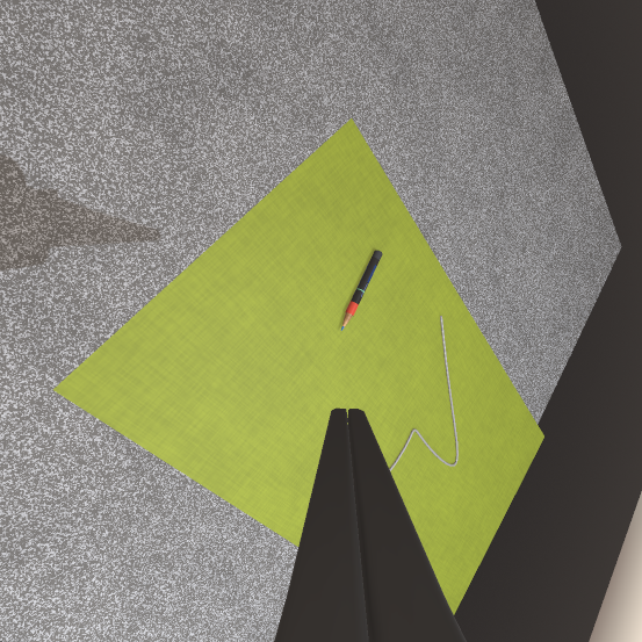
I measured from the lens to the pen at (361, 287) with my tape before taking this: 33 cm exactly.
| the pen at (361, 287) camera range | 33 cm |
